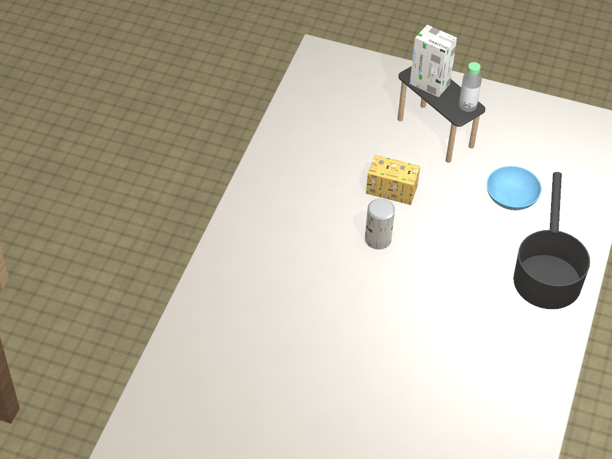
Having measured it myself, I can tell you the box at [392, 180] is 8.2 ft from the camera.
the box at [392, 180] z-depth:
8.2 ft
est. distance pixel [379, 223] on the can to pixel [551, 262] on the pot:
1.1 ft
